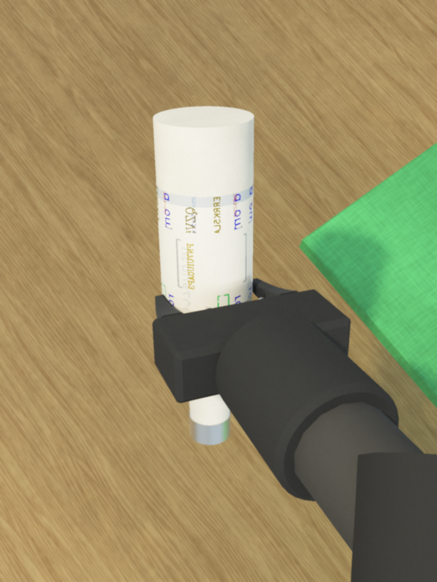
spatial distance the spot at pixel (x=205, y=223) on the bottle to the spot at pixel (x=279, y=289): 7.1 cm
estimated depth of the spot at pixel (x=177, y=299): 44.3 cm
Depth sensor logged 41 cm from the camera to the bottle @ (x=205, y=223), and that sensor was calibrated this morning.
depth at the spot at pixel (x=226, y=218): 41.2 cm
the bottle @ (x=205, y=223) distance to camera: 41 cm
